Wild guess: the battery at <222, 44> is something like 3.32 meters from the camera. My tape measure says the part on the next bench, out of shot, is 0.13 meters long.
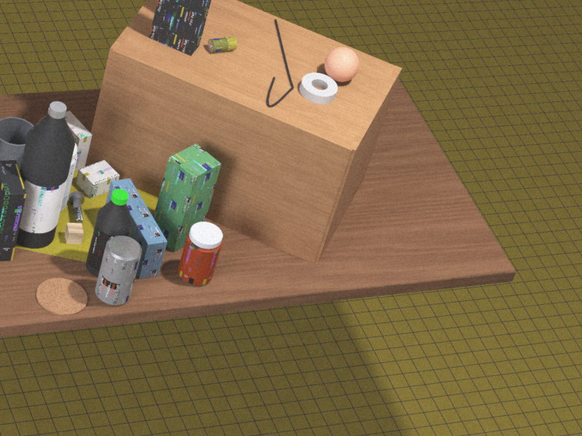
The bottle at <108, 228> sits 3.93 meters from the camera.
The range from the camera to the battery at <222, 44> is 4.1 meters.
